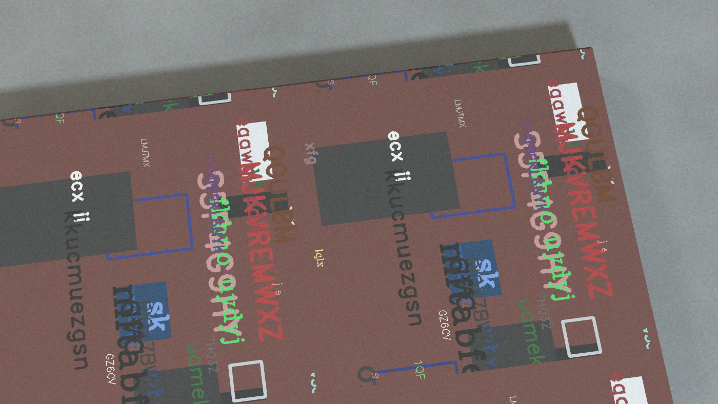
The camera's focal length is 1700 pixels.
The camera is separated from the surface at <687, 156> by 46.4 cm.
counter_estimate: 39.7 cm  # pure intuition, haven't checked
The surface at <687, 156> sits 46.4 cm from the camera.
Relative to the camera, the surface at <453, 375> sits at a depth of 42.2 cm.
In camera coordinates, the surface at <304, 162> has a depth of 44.7 cm.
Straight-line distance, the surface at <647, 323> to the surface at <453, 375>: 5.1 cm.
